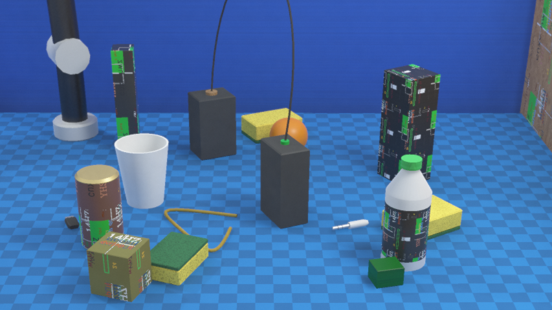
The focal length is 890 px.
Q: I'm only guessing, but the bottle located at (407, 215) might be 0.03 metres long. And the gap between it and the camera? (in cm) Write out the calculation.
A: True size ≈ 16.3 cm
Edges: (402, 264), (412, 155)
Size in the image = sqrt((412 - 402)^2 + (264 - 155)^2) = 109 px
Distance = focal length * true size / size in the image = 890 * 16.3 / 109 = 133.1 cm
